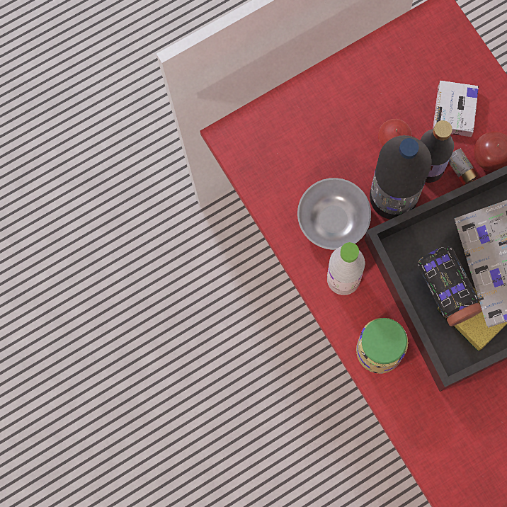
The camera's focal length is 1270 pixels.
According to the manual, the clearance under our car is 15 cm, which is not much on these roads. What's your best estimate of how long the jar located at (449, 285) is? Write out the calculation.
Depth ≈ 216.6 cm
Edges: (432, 251), (466, 319)
Apparent size = √((466 − 432)² + (319 − 251)²) = 76 px
Physical size = depth × apparent size ÷ focal length = 216.6 × 76 ÷ 1270 = 13.0 cm
